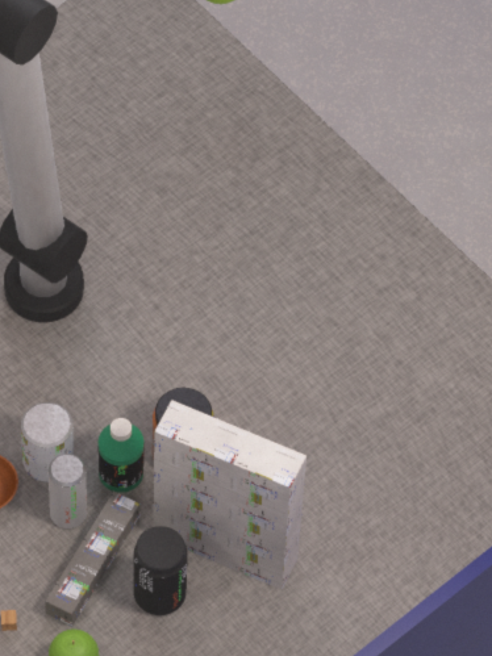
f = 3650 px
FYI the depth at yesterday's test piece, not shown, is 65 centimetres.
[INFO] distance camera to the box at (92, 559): 513 centimetres
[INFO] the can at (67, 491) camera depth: 510 centimetres
